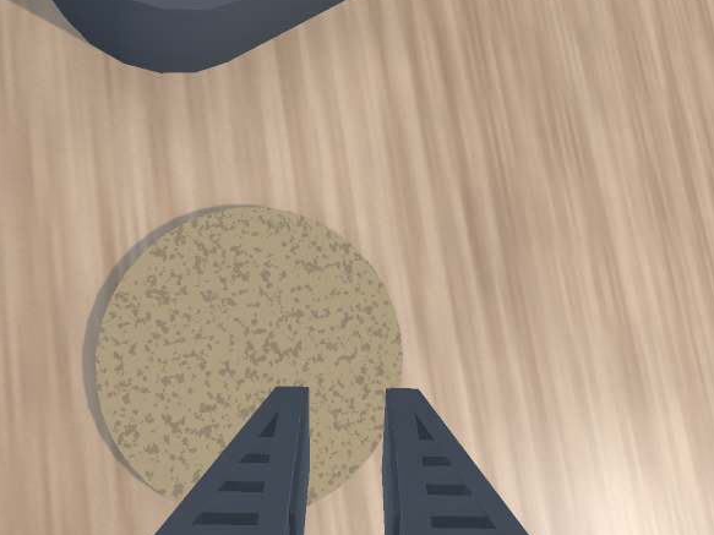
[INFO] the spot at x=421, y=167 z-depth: 21.3 cm.
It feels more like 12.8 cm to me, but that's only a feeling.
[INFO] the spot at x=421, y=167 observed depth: 21.3 cm.
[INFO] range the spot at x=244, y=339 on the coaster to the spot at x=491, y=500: 12.3 cm.
